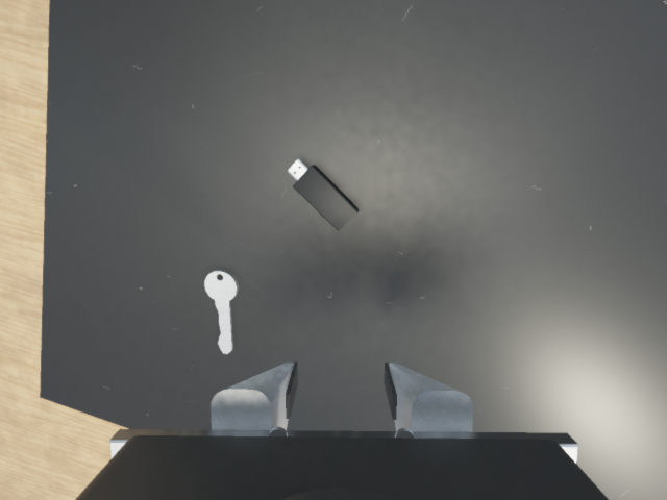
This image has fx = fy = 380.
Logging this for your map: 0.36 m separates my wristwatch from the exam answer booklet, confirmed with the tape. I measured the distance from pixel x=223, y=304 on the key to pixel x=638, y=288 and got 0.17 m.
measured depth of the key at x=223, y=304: 0.17 m
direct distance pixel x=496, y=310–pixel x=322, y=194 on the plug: 0.09 m
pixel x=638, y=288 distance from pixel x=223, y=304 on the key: 0.17 m
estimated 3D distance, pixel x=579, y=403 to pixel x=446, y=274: 0.08 m
